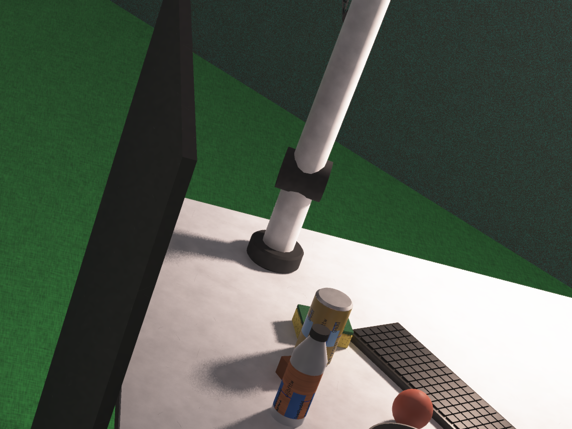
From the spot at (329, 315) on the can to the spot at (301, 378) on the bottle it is 20 cm.
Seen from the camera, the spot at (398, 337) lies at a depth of 273 cm.
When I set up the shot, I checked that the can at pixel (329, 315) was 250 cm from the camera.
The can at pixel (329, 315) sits 250 cm from the camera.
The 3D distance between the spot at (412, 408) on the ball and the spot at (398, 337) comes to 28 cm.
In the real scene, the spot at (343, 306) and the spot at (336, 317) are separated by 2 cm, point to point.
